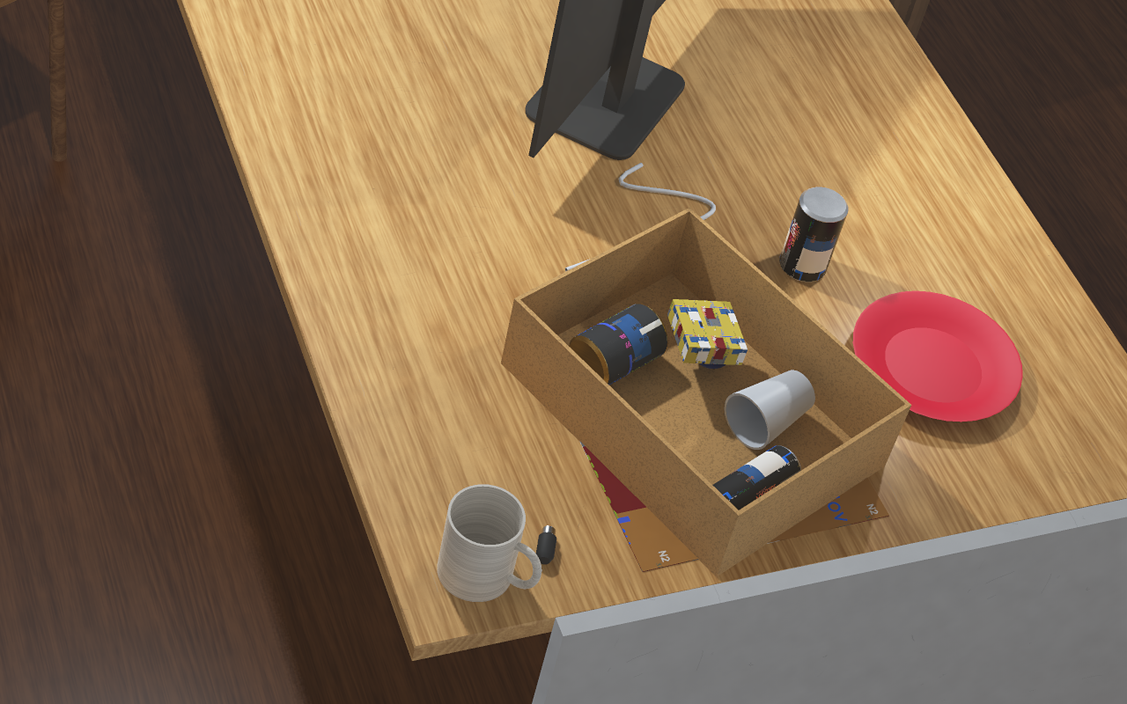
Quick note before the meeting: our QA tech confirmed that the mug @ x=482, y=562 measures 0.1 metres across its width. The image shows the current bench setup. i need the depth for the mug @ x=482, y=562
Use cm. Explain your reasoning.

Real span ≈ 10.0 cm (given)
Edge pixels: (439, 555), (523, 530)
Span in the image = √((523 − 439)² + (555 − 530)²) = 88 px
Focal length ≈ 2100 px
Depth = focal length × real span / span in the image = 2100 × 10.0 / 88 = 238.6 cm
